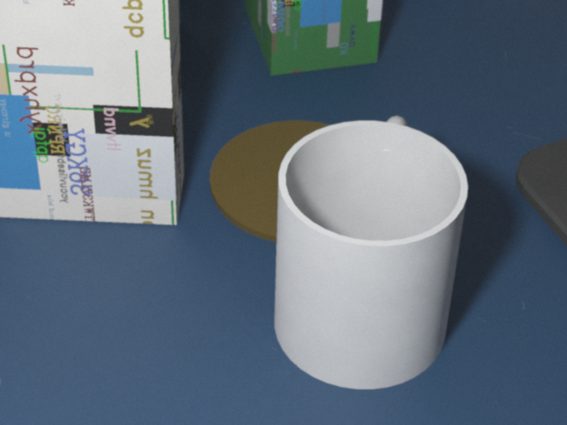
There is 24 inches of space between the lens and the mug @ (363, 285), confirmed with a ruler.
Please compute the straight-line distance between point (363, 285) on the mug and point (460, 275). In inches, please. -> Approx. 4.7 inches.
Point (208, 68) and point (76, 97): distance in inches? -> Approx. 6.8 inches.
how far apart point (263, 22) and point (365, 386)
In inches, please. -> Approx. 10.7 inches.
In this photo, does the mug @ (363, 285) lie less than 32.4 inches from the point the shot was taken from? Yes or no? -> Yes.
